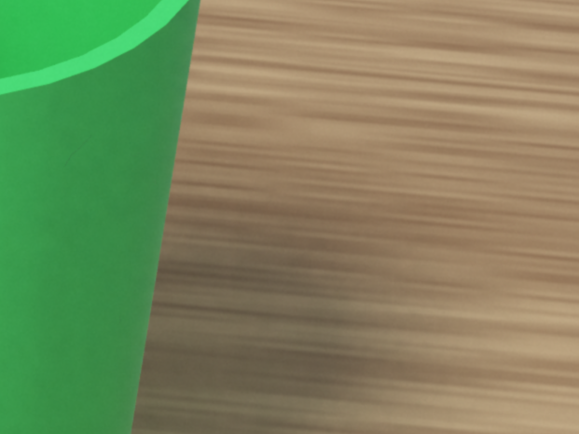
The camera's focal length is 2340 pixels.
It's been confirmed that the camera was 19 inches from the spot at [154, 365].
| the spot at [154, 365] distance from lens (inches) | 19 |
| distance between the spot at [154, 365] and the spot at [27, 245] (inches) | 5.1 |
